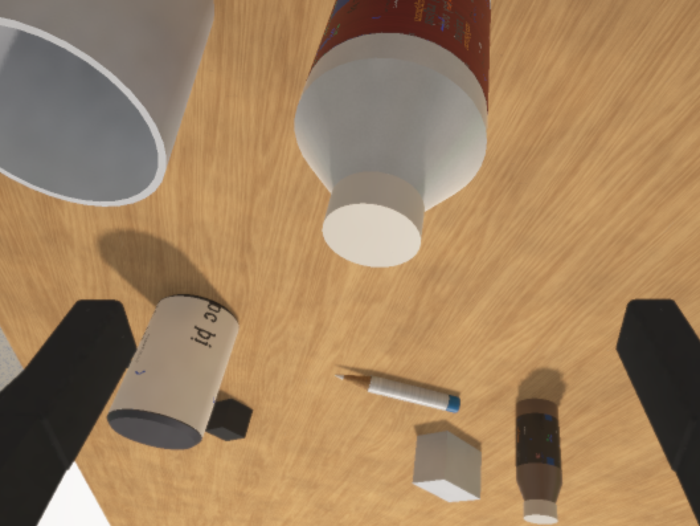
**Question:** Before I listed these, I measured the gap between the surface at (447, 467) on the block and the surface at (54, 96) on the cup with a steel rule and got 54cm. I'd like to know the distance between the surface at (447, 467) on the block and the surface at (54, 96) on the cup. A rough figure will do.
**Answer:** 54cm

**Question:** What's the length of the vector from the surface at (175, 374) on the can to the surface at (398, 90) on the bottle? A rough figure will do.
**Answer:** about 35cm

